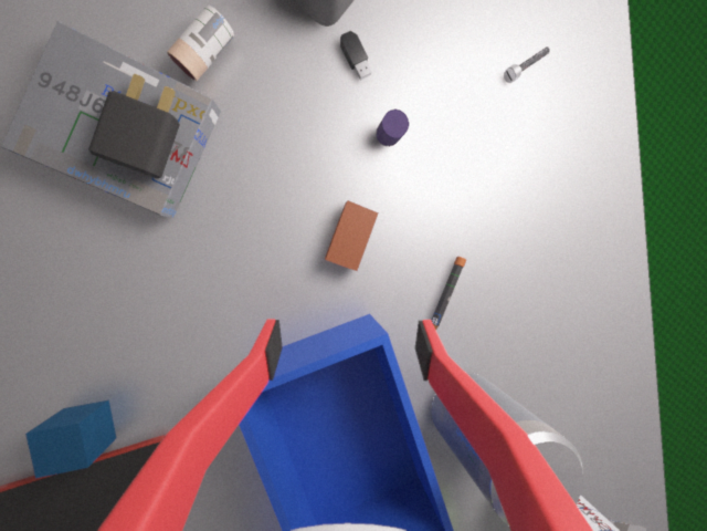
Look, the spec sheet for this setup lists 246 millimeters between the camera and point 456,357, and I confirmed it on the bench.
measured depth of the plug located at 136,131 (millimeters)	169
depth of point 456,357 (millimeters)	246
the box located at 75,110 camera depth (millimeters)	177
